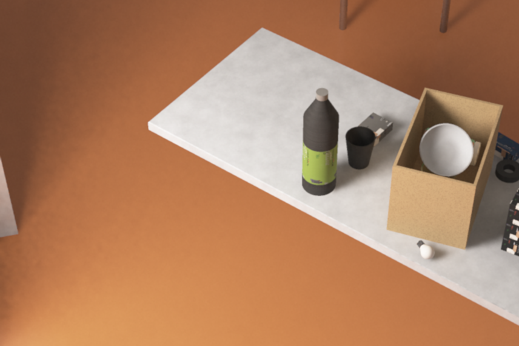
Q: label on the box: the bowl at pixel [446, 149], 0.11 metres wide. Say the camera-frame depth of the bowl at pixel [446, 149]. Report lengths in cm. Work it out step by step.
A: Physical span = 11.0 cm (given)
Opposite edges: (419, 149), (472, 149)
Span in the image = 472 - 419 = 53 px
Focal length: about 1190 px
Distance from the camera = focal length * physical span / span in the image = 1190 * 11.0 / 53 = 247.0 cm
